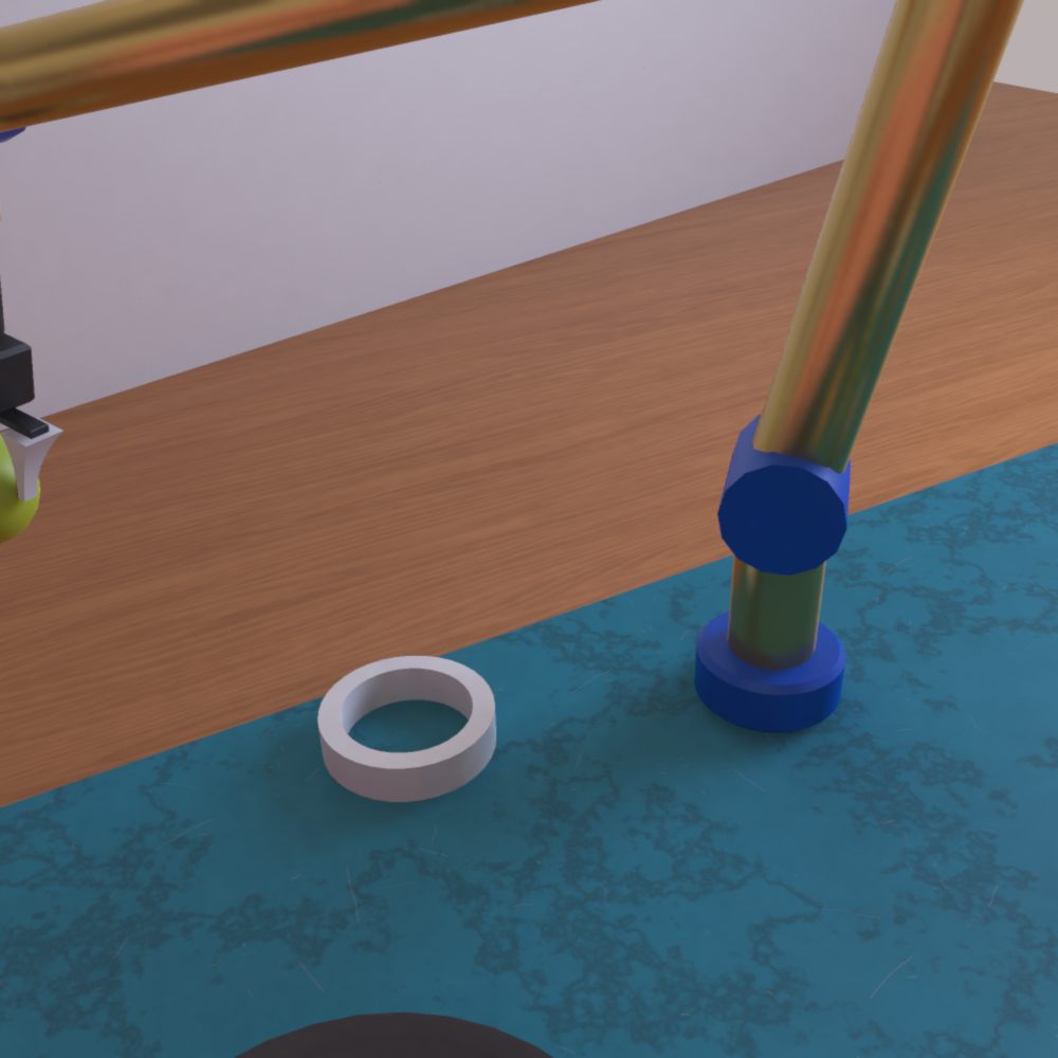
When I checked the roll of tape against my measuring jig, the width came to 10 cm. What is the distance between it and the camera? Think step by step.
Physical span = 10.0 cm (given)
Opposite edges: (318, 728), (495, 728)
Span in pixels = 495 - 318 = 177 px
Focal length ≈ 1180 px
Distance = focal length * physical span / span in pixels = 1180 * 10.0 / 177 = 66.7 cm
